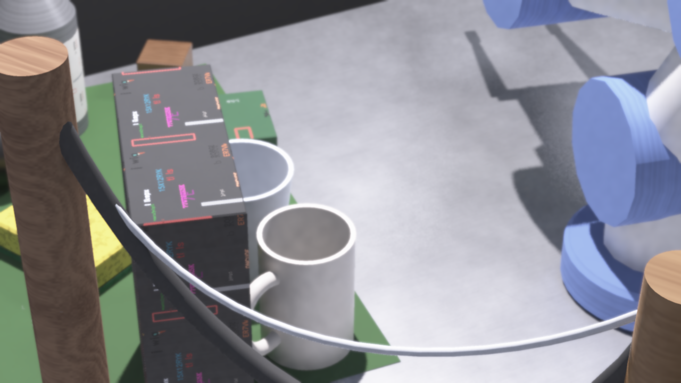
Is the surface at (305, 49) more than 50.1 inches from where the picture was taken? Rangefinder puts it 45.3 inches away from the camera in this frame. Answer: no
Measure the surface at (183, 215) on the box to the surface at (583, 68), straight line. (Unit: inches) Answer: 23.1 inches
